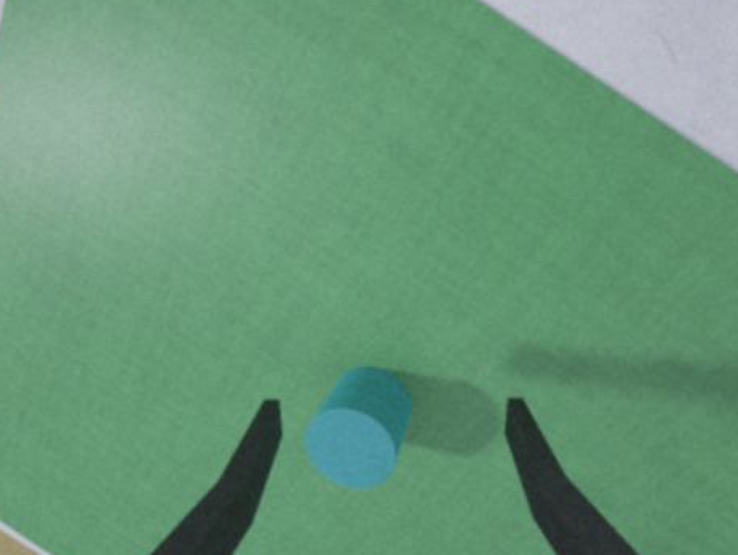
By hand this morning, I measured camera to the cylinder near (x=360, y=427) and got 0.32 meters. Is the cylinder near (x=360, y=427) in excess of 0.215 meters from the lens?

yes

